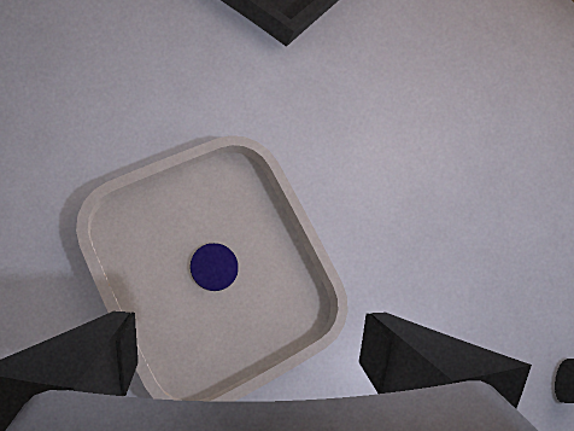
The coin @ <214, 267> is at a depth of 19.8 centimetres.
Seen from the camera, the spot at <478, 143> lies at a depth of 29.8 centimetres.
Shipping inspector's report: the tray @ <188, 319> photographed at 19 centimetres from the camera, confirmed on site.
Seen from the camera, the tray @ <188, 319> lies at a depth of 19 centimetres.
